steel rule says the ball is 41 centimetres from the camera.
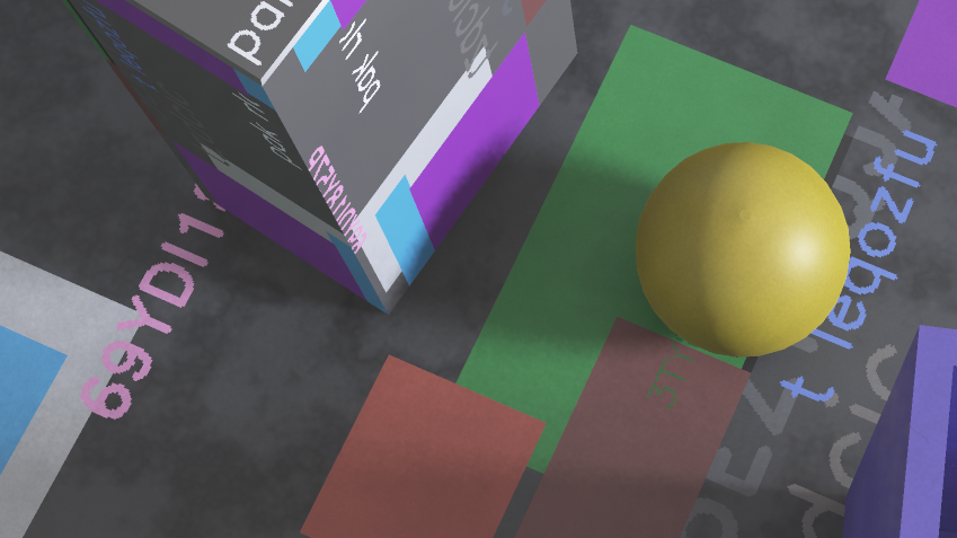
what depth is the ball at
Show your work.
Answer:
Distance from the camera ≈ 41.0 cm (from the question)
There's nothing to calculate: the depth is 41.0 cm.
